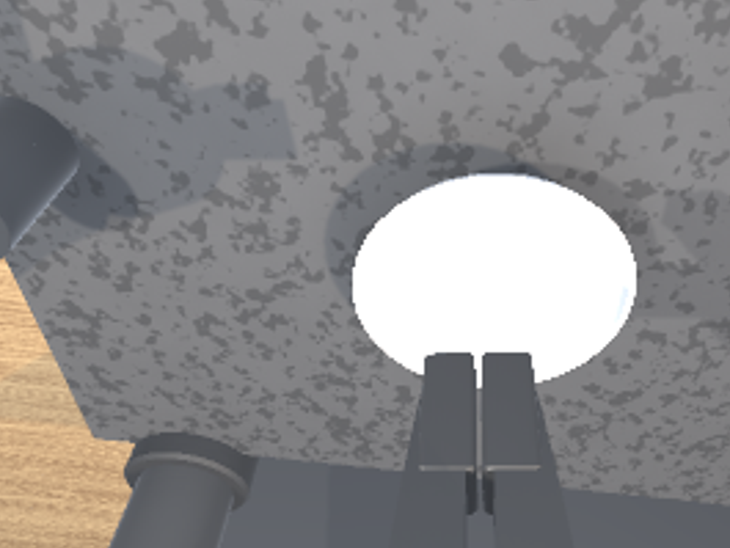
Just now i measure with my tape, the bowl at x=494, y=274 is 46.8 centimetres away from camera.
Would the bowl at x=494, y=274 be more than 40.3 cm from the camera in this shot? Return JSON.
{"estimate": true}
